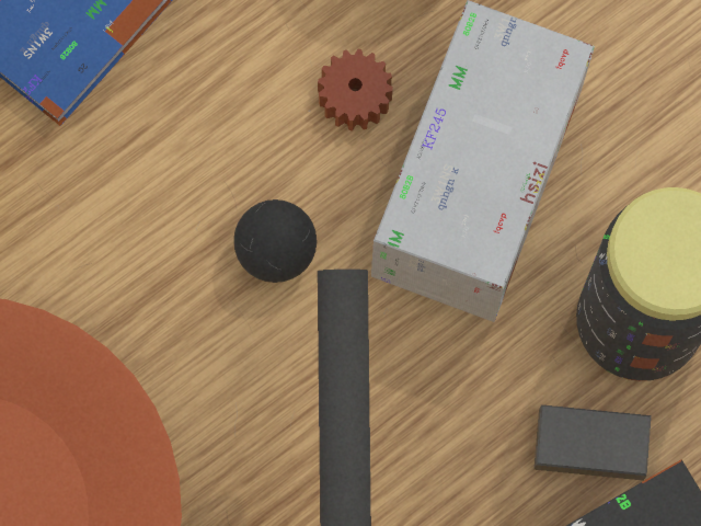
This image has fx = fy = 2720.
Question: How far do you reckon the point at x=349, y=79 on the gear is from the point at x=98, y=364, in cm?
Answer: Just about 18.5 cm.

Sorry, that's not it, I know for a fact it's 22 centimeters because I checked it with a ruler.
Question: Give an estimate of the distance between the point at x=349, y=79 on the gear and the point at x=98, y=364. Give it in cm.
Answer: You said it's 22 cm.

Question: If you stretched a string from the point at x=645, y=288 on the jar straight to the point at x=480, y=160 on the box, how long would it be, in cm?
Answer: 14.7 cm

